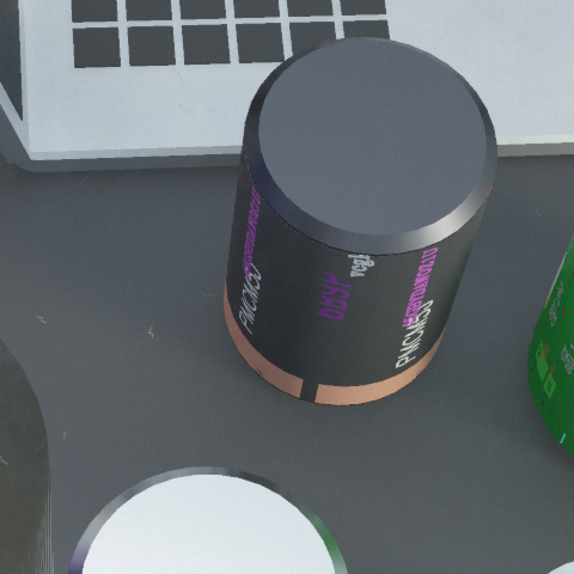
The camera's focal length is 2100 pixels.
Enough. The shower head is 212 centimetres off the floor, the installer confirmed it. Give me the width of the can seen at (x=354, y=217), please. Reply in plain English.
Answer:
In reality, the can seen at (x=354, y=217) is 7.1 centimetres wide.
